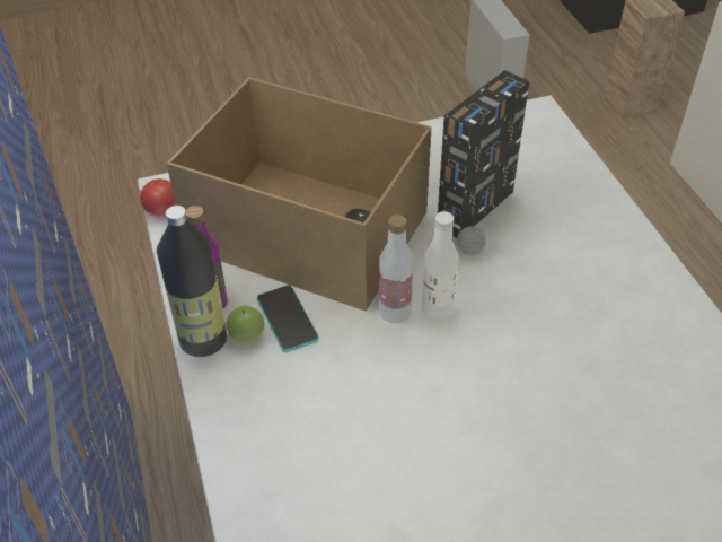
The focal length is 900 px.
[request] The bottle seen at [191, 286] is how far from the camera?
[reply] Around 1.47 m.
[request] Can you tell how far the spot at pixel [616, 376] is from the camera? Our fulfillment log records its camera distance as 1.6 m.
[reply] 1.6 m.
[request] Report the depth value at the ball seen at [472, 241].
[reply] Around 1.77 m.
